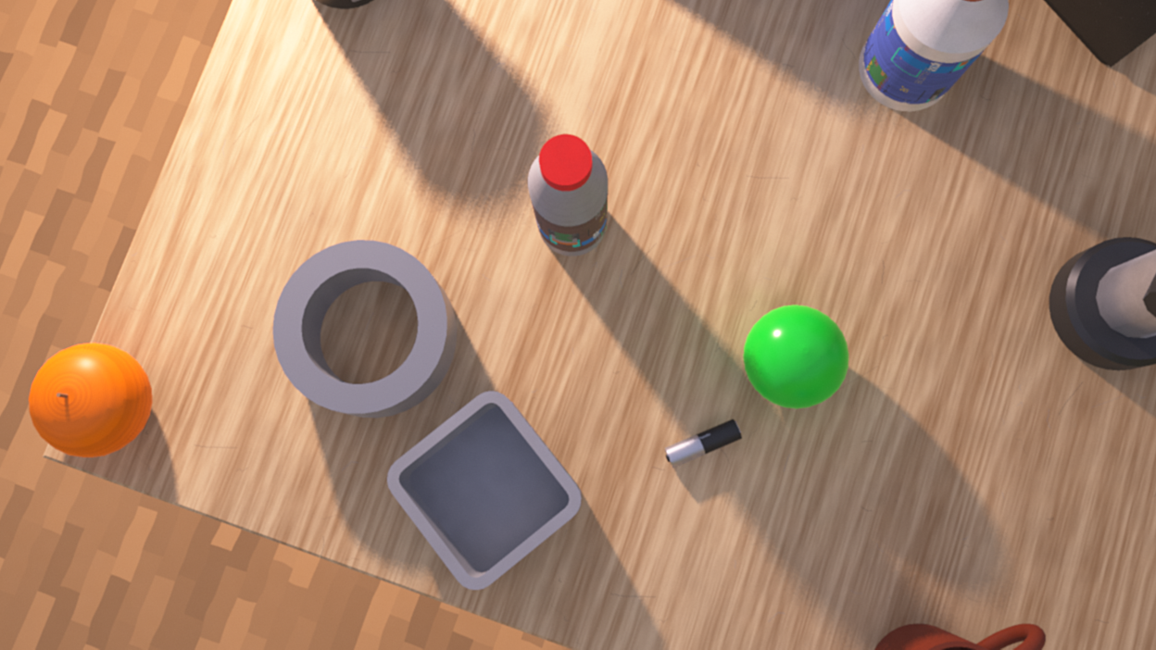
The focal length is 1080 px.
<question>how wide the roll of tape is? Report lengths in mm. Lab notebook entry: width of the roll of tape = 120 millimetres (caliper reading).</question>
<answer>120</answer>
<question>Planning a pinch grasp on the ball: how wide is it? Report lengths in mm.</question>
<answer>65</answer>
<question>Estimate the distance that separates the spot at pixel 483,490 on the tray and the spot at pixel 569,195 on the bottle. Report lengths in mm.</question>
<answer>221</answer>
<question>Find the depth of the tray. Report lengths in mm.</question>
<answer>732</answer>
